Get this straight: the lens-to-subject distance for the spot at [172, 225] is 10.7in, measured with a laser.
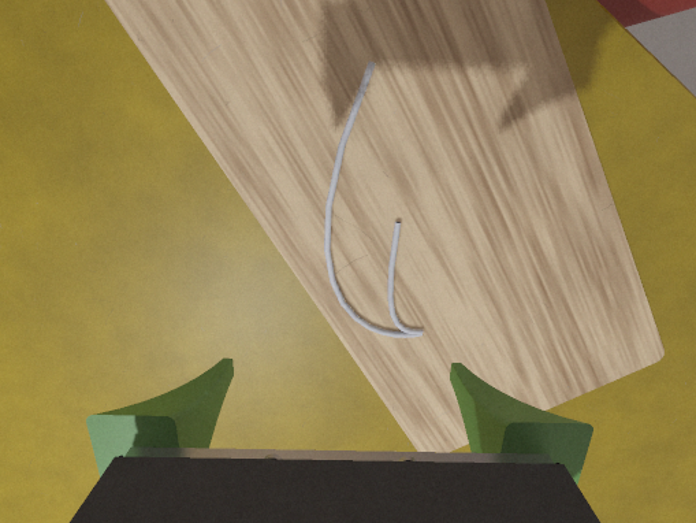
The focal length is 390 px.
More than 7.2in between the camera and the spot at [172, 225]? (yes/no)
Yes.

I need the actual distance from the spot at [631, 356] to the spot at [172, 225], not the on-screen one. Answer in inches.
About 14.4in.

